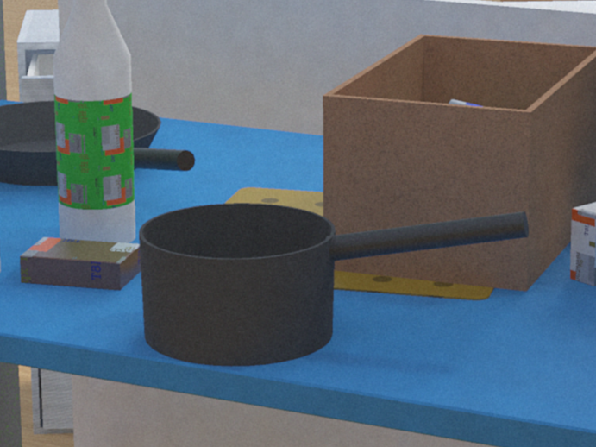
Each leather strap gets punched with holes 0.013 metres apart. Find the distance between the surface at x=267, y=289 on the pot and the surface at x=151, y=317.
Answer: approximately 0.11 metres
